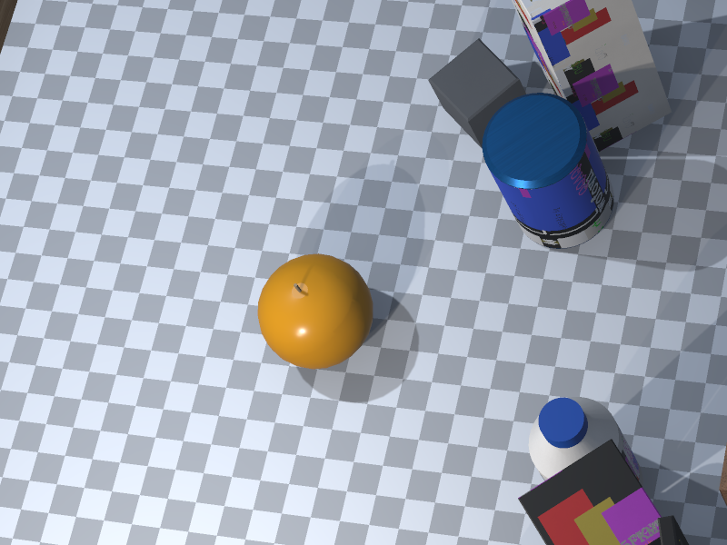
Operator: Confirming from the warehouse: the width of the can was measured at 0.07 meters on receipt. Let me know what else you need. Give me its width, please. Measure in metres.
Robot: 0.07 meters
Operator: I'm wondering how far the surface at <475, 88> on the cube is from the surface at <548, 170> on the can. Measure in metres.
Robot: 0.13 meters
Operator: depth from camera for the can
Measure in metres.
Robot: 1.59 meters
